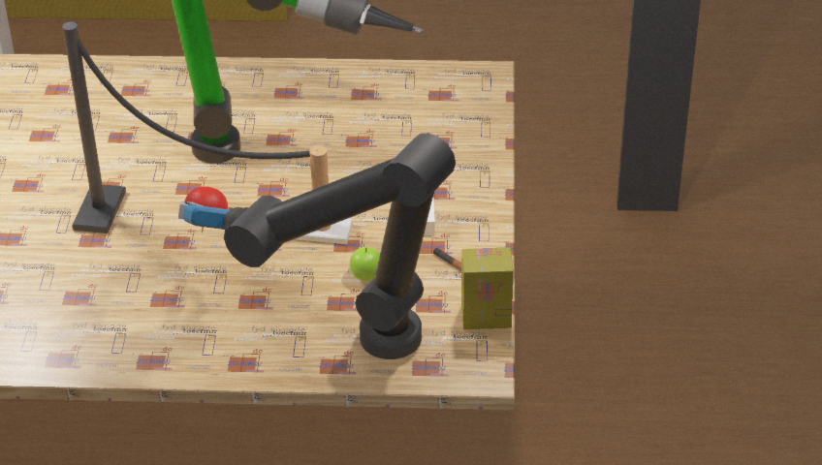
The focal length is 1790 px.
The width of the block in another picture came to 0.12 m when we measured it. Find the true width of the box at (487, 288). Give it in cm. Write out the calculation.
Distance from the camera ~ 294.2 cm
Opposite edges: (461, 288), (512, 288)
Span in pixels = 512 - 461 = 51 px
Real span = distance from the camera * span in pixels / focal length = 294.2 * 51 / 1790 = 8.4 cm
